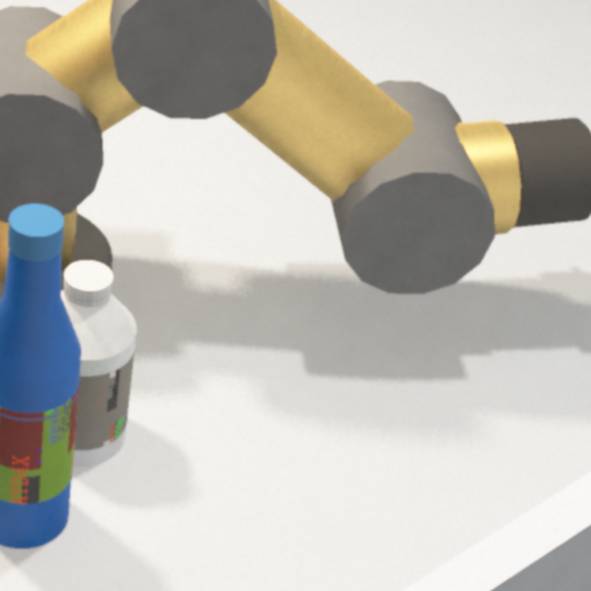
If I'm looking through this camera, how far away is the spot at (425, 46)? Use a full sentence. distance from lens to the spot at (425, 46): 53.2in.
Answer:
The spot at (425, 46) sits 53.2in from the camera.
